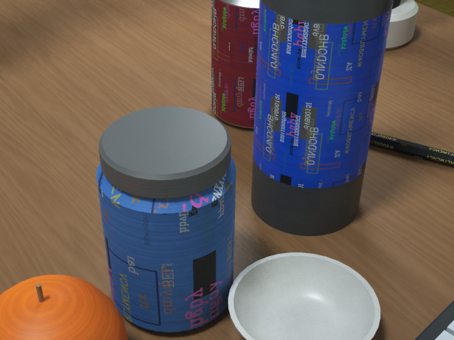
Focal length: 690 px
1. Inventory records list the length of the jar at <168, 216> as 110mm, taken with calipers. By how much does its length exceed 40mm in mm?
70mm
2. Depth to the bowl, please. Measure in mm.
Approx. 355mm
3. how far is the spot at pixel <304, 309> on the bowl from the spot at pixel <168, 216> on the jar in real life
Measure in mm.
Approx. 102mm
